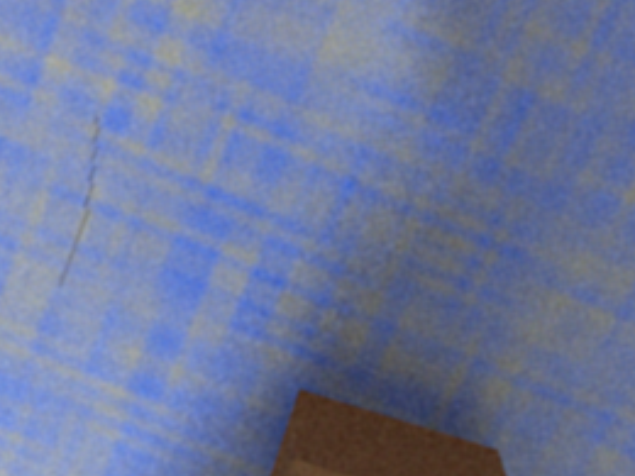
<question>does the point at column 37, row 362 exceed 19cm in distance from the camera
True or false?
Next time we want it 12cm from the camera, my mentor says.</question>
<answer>False</answer>
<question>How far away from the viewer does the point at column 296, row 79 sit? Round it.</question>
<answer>12cm</answer>
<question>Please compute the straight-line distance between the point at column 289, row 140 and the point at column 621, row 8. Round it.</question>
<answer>5cm</answer>
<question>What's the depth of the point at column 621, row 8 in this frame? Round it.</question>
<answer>12cm</answer>
